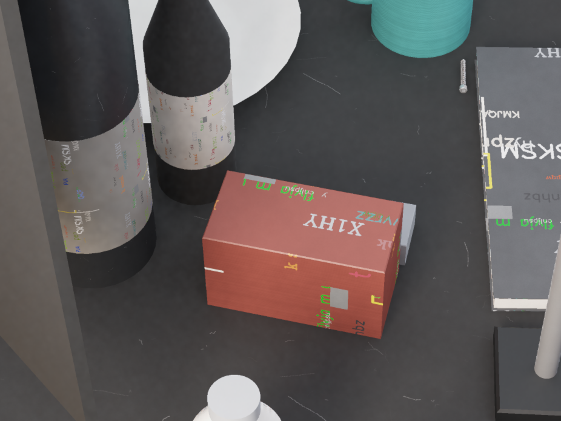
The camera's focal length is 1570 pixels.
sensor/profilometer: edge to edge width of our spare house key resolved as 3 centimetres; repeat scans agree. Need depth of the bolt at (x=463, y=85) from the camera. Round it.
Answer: 124 centimetres
